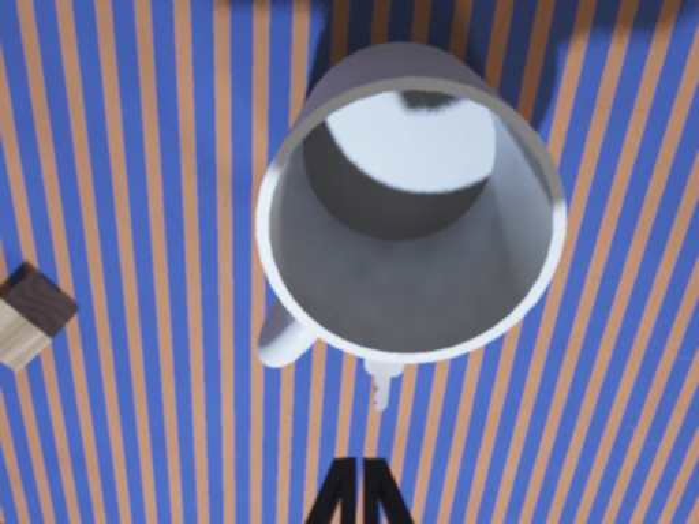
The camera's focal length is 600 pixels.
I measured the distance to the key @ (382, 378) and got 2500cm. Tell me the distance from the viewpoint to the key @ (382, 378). I think there's been a mix-up: it looks like 27.4cm, not 2500cm.
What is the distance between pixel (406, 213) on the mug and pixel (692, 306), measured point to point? 13.1cm
